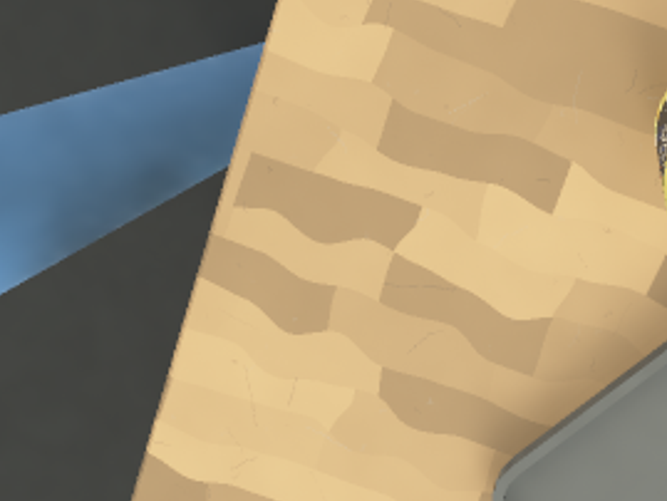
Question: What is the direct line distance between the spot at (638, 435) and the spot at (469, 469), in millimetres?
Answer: 75 mm

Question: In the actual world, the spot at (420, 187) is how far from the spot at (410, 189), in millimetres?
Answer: 4 mm

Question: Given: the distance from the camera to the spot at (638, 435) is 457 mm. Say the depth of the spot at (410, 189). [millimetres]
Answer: 457 mm

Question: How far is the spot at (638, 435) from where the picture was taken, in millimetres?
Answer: 457 mm

